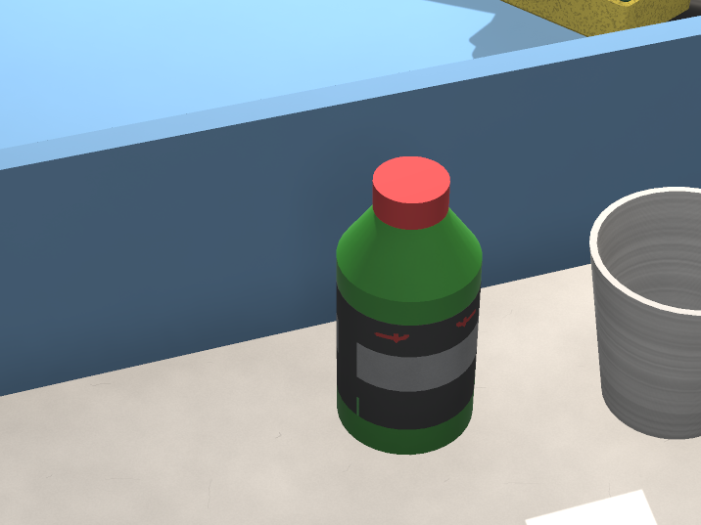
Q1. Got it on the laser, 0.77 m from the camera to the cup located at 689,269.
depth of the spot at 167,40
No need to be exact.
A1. approximately 0.98 m

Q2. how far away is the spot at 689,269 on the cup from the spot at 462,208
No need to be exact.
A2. approximately 0.1 m

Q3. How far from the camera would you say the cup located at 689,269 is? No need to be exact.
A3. 0.77 m

